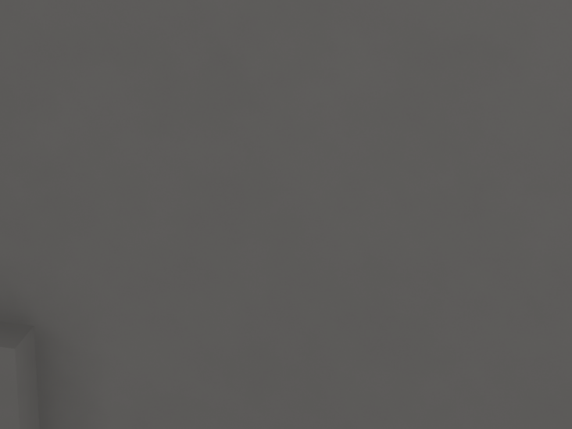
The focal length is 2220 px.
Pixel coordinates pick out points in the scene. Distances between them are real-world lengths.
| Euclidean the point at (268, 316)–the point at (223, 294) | 1 inch |
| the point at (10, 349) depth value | 42 inches |
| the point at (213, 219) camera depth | 40.9 inches |
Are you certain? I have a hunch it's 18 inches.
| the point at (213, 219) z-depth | 40.9 inches |
